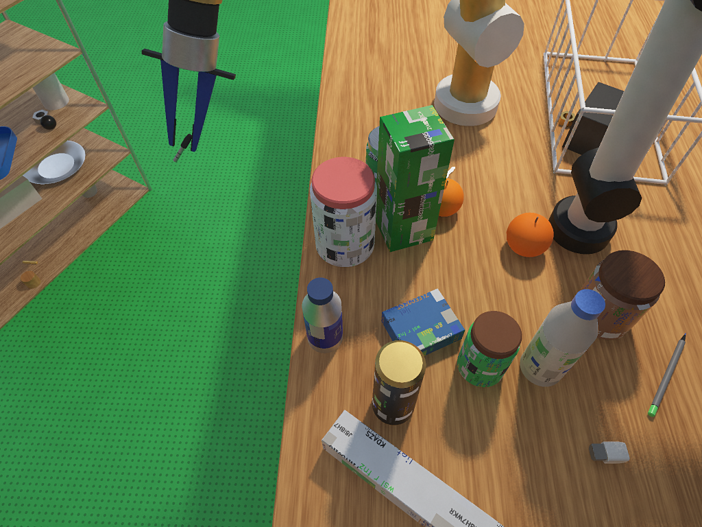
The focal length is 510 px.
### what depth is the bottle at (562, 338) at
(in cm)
56 cm

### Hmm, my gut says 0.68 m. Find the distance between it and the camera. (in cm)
56 cm

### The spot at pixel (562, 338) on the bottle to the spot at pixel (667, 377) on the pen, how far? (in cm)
20.6 cm

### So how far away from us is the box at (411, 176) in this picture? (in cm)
64.9 cm

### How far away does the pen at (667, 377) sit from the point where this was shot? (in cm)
65.4 cm

